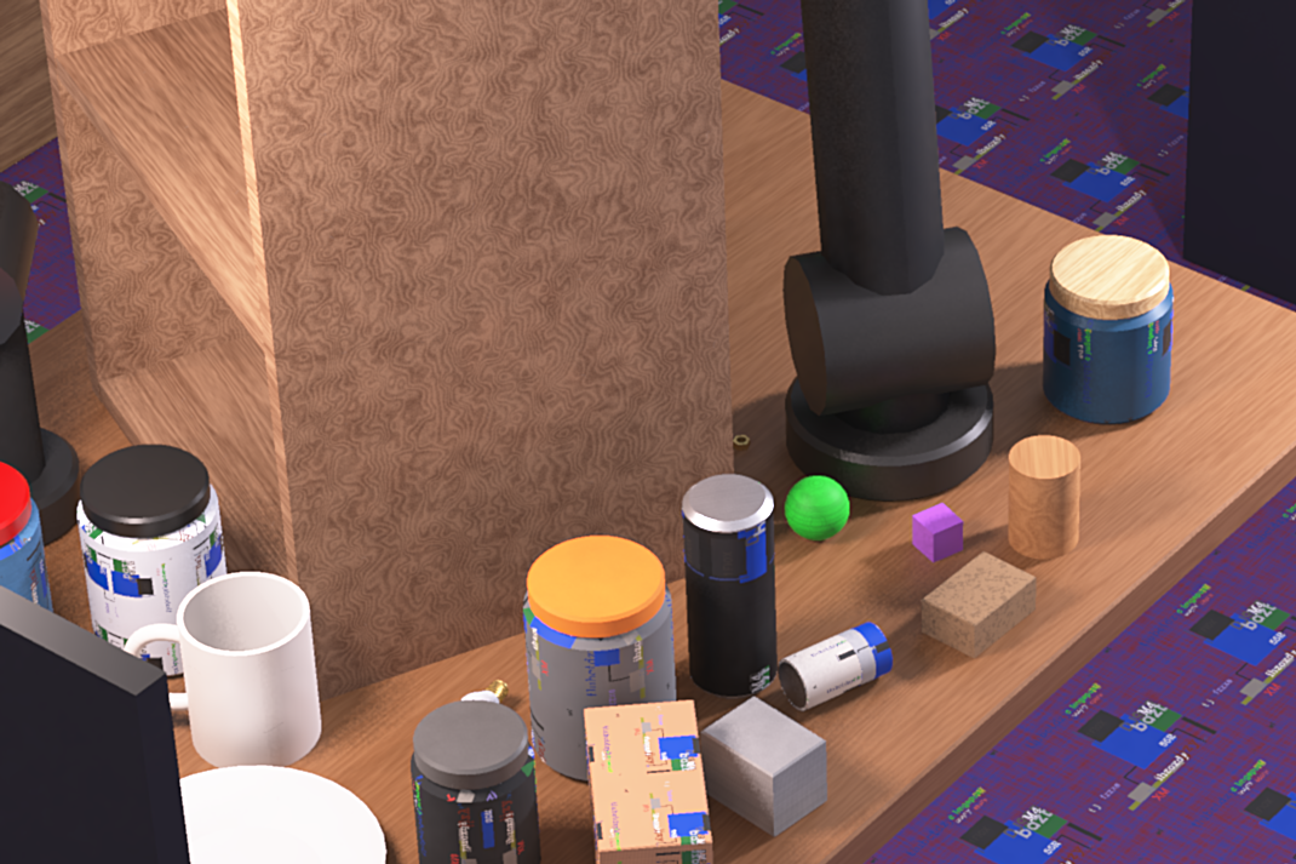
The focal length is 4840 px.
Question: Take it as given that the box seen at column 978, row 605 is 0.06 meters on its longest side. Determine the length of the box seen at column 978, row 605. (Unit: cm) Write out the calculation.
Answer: Real span ≈ 6.0 cm, as given
So the length is 6.0 cm.
